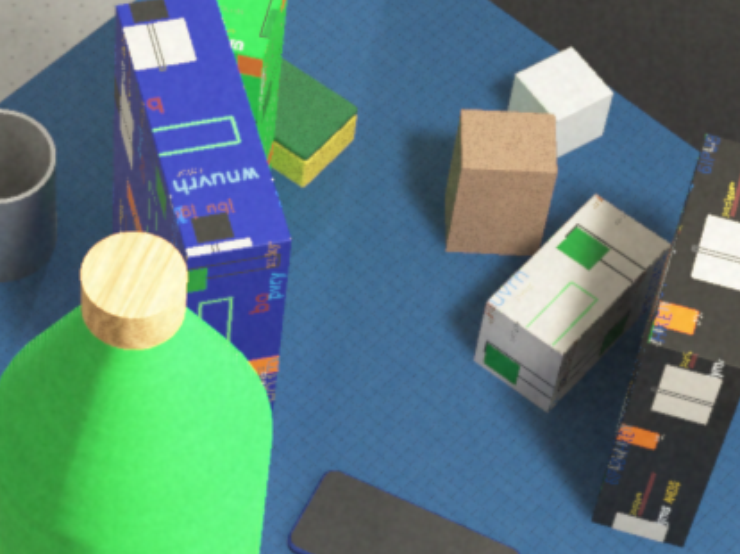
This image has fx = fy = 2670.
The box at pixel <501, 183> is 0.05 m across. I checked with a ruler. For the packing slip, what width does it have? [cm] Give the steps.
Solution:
Actual size ≈ 5.0 cm (from the question)
There's nothing to calculate: the width is 5.0 cm.
